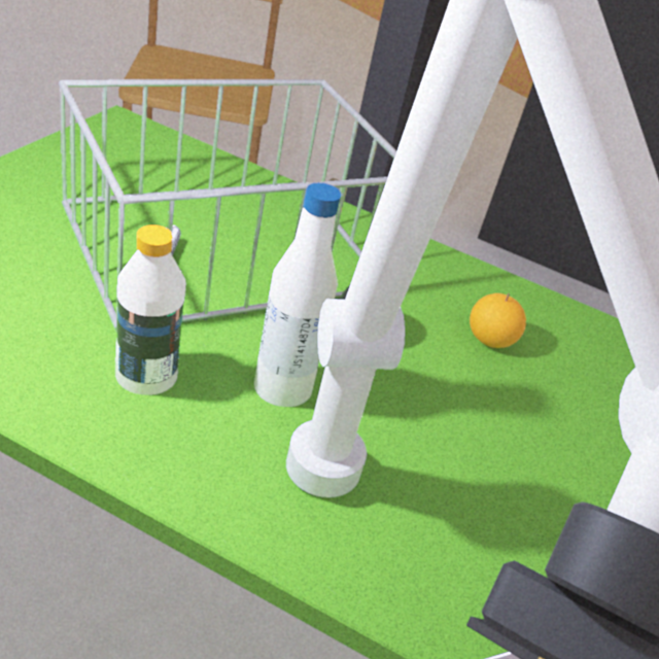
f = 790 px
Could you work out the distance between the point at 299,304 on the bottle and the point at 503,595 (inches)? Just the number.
14
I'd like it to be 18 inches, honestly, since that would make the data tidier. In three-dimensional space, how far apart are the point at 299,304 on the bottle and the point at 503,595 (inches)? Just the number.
14
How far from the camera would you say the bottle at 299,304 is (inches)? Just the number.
27.9
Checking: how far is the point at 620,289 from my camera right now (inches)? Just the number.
15.7
